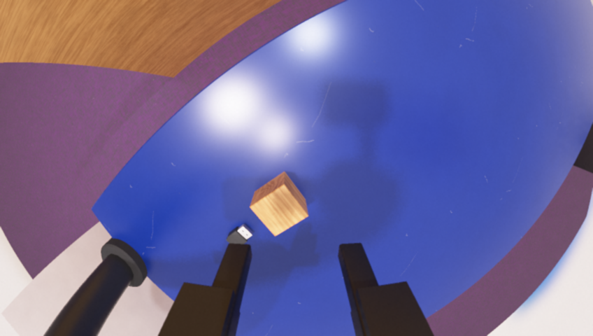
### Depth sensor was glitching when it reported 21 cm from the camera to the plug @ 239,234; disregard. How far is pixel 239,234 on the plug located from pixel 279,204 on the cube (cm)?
7.9 cm

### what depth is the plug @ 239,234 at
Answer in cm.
24.8 cm

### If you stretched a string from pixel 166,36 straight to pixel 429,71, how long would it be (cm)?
72 cm

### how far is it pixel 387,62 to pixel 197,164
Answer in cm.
23.9 cm

